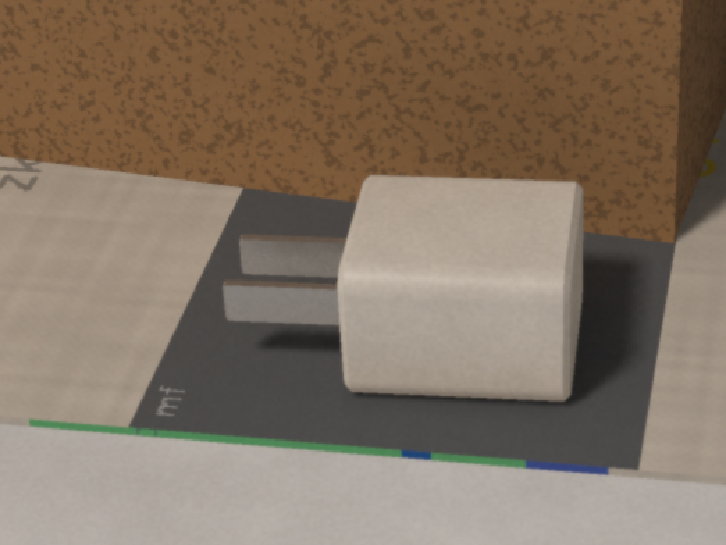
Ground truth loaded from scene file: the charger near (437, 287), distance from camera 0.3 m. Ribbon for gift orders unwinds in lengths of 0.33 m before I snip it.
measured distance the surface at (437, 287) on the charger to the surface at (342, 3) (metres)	0.06
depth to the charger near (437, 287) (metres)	0.3
